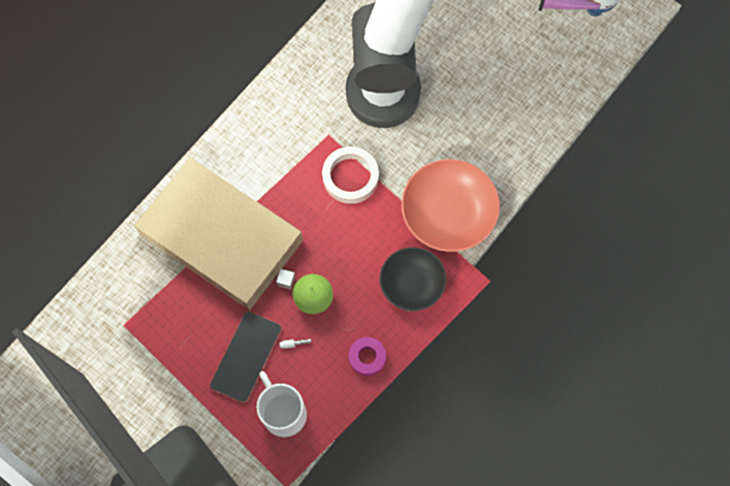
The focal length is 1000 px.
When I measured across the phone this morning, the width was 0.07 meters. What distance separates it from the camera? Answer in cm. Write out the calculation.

Real size ≈ 7.0 cm, as given
Edge pixels: (227, 348), (264, 366)
Size in the image = √((264 − 227)² + (366 − 348)²) = 41 px
Distance = focal length × real size / size in the image = 1000 × 7.0 / 41 = 170.7 cm
